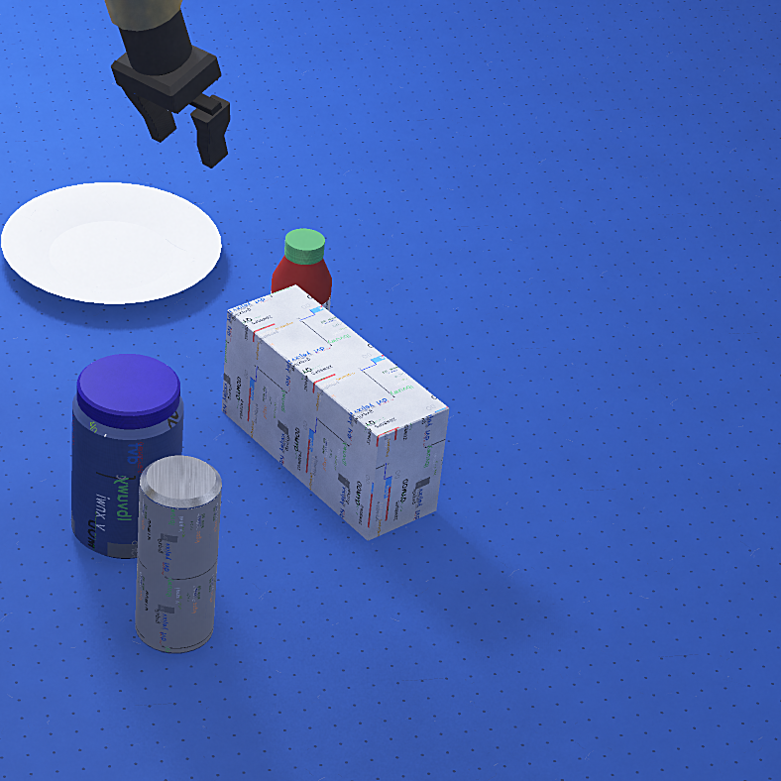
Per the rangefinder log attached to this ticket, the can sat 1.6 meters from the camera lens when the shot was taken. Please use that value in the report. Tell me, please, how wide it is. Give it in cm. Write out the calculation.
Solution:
Depth ≈ 160.0 cm (given)
Edge pixels: (137, 552), (217, 557)
Size in pixels = √((217 − 137)² + (557 − 552)²) = 80 px
Focal length ≈ 2400 px
True size = depth × size in pixels ÷ focal length = 160.0 × 80 ÷ 2400 = 5.3 cm
